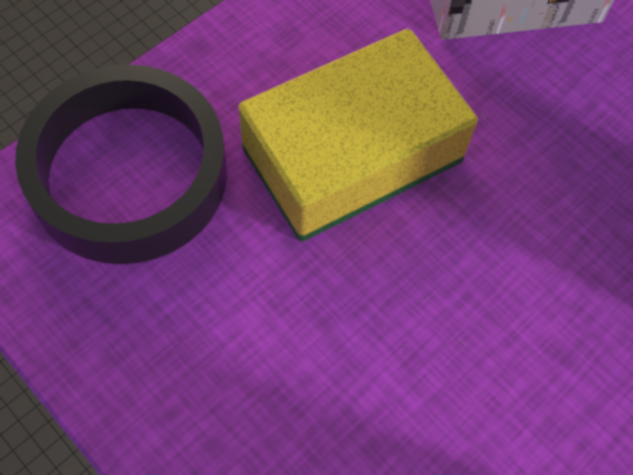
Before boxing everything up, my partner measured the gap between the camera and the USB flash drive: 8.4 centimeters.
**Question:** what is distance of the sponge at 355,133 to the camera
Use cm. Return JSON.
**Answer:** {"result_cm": 38.1}

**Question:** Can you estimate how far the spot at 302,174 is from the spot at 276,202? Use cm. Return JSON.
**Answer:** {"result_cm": 3.7}

